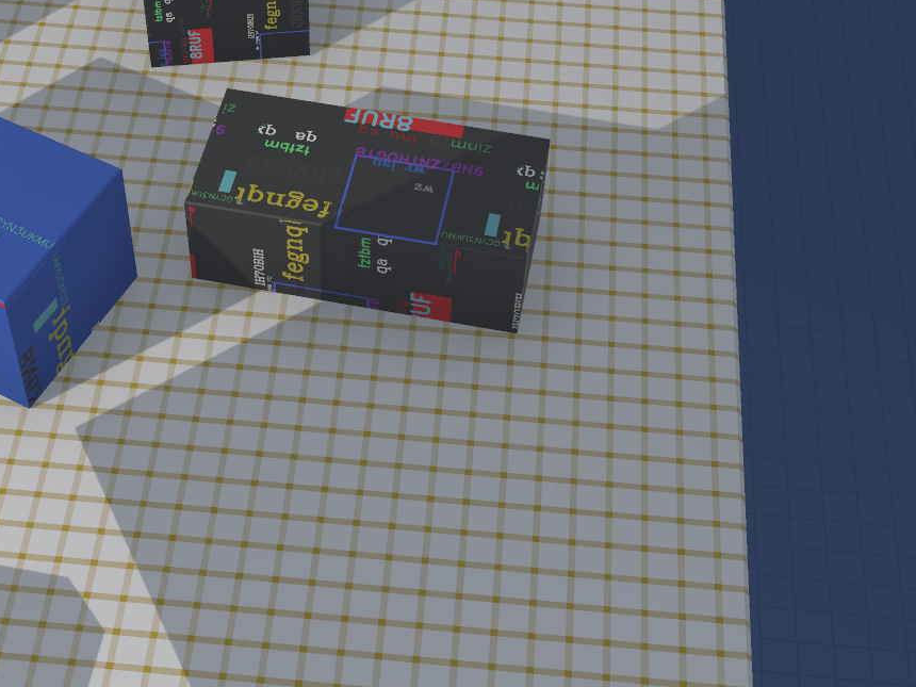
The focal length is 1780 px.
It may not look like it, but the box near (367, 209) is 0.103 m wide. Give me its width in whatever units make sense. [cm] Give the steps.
True size = 10.3 cm (from the question)
So the width is 10.3 cm.
